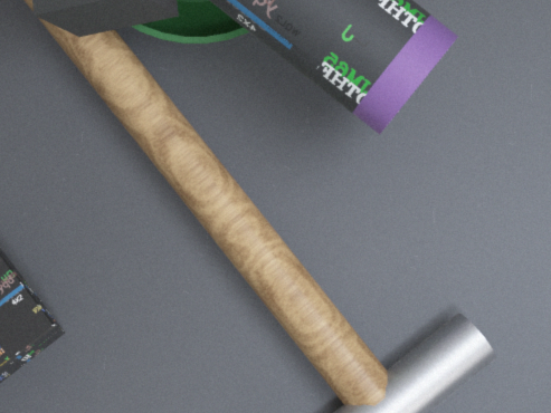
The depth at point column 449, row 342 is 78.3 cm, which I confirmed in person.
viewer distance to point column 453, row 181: 81.5 cm.
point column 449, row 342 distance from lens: 78.3 cm.
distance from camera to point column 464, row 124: 81.8 cm.
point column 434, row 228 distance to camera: 81.2 cm.
